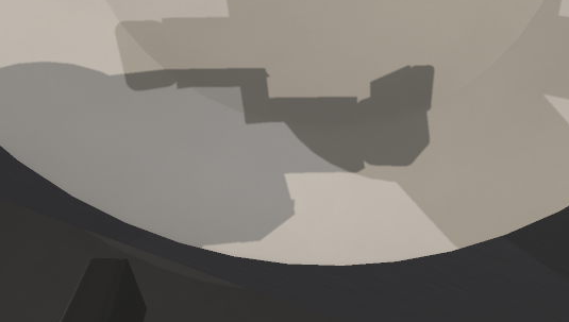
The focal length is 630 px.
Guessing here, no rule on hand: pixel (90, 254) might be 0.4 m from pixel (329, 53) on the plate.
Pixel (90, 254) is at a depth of 0.67 m.
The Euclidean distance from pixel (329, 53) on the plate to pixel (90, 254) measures 0.54 m.
